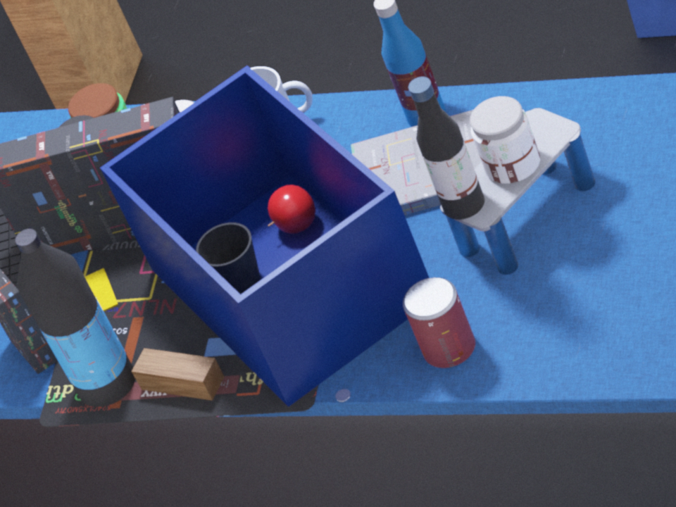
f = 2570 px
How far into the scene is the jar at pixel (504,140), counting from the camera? 3.47 metres
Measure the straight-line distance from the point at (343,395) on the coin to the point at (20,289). 0.46 metres
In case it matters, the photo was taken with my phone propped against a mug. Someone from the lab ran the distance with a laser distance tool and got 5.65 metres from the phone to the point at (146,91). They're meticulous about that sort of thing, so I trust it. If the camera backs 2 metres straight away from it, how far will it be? 7.65 metres
